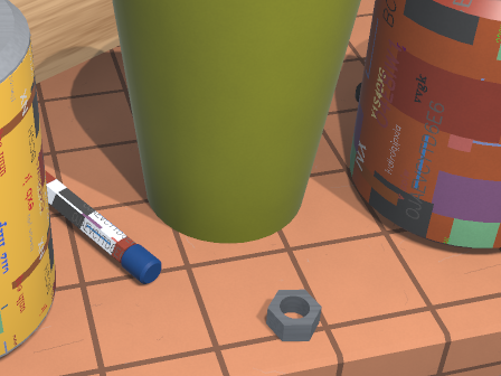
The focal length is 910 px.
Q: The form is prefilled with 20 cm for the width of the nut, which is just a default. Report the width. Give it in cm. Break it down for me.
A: Depth ≈ 30.9 cm
Endpoints: (267, 315), (320, 315)
Size in the image = 320 − 267 = 53 px
Physical size = depth × size in the image / focal length = 30.9 × 53 / 910 = 1.8 cm
